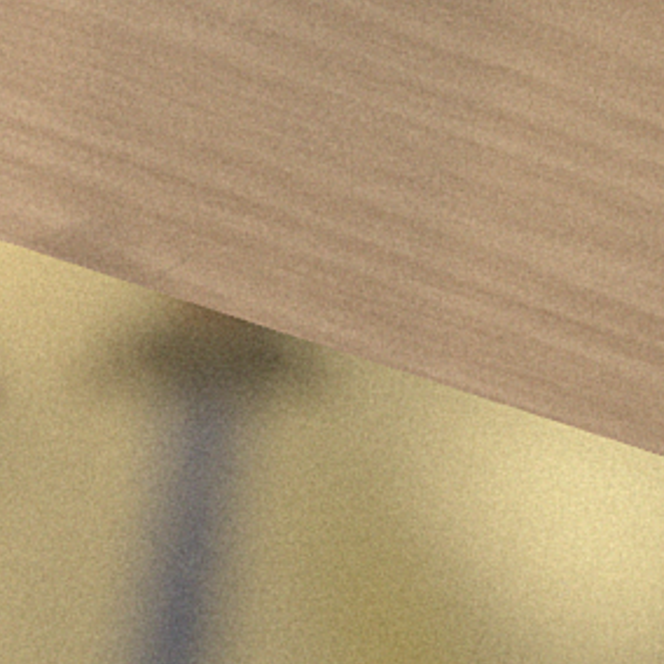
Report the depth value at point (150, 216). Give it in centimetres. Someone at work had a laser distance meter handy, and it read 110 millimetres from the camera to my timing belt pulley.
21 centimetres
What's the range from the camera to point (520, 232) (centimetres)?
22 centimetres
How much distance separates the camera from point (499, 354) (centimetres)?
22.2 centimetres
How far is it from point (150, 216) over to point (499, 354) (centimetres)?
9.2 centimetres
